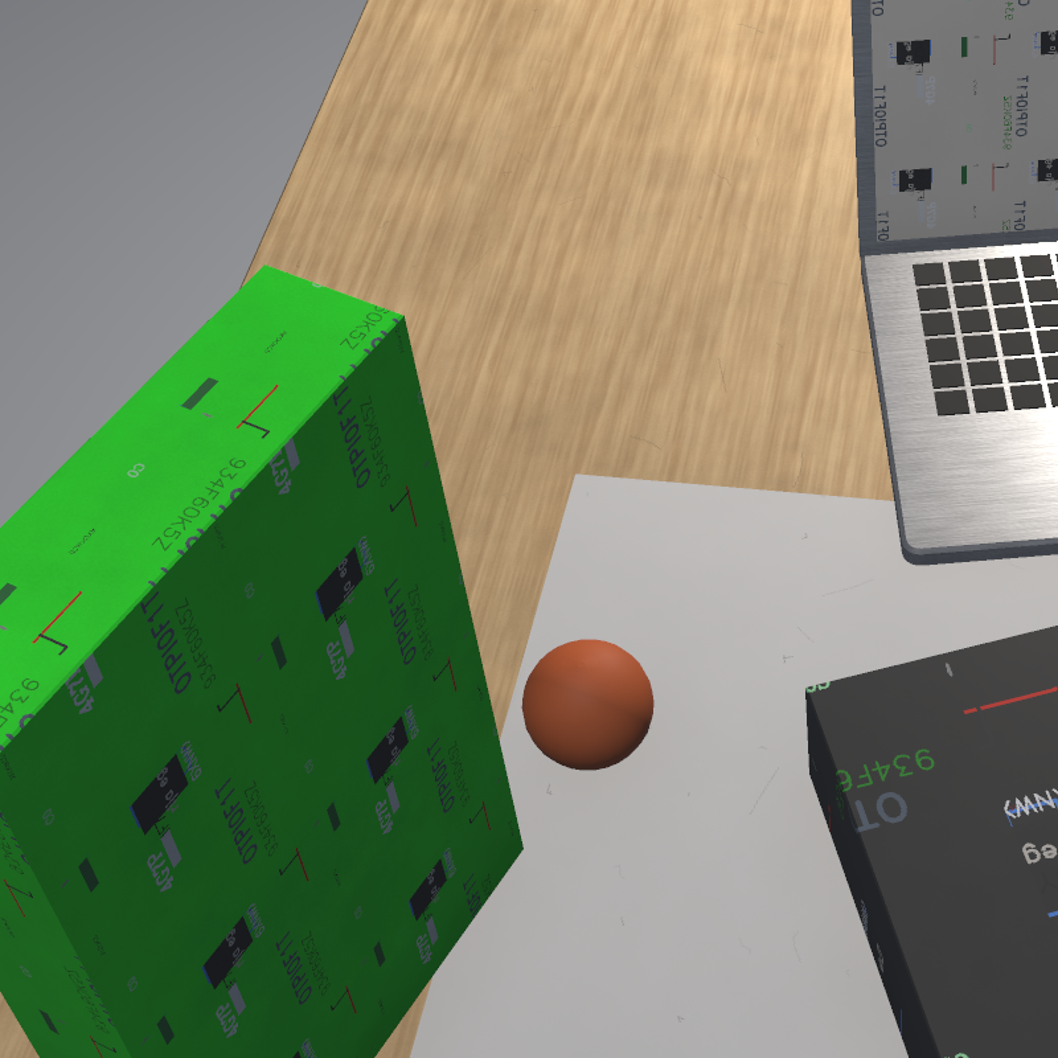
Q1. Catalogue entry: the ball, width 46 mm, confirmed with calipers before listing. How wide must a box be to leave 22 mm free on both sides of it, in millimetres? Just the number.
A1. 90

